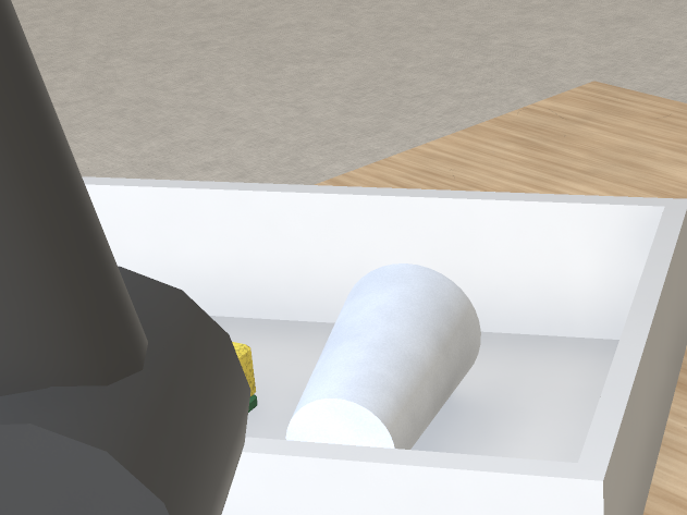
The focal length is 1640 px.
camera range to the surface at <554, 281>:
0.81m.
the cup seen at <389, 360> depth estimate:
0.68m.
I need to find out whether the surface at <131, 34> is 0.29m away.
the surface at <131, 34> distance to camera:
4.83m.
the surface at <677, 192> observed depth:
0.99m.
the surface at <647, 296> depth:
0.68m.
